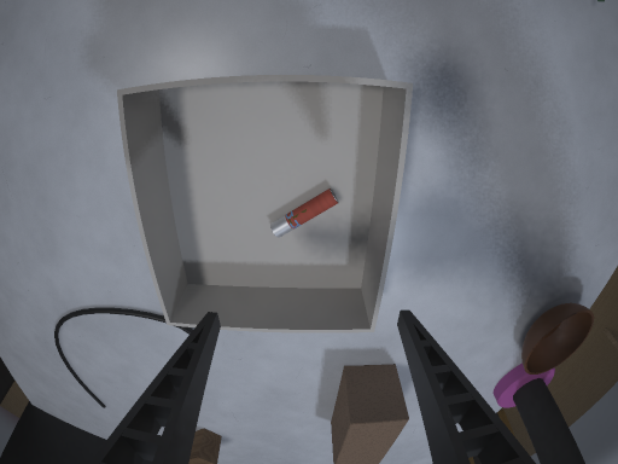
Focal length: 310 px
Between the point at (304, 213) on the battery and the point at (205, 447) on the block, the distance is 351 mm.
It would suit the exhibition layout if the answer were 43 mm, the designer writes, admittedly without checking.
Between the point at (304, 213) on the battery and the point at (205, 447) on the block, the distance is 351 mm.
